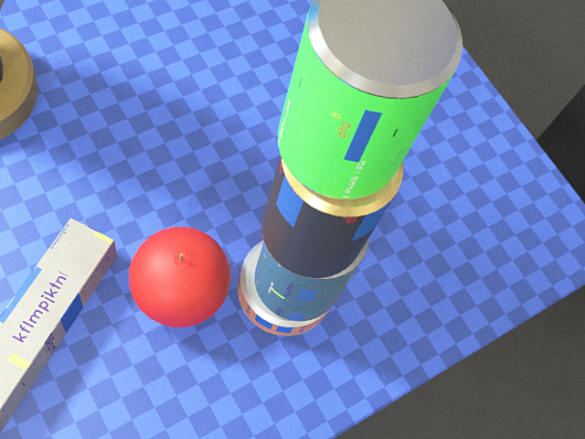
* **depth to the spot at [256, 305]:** 62 centimeters
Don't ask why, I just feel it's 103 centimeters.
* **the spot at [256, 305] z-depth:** 62 centimeters
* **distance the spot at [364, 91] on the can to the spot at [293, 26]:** 49 centimeters
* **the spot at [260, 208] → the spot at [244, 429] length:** 20 centimeters
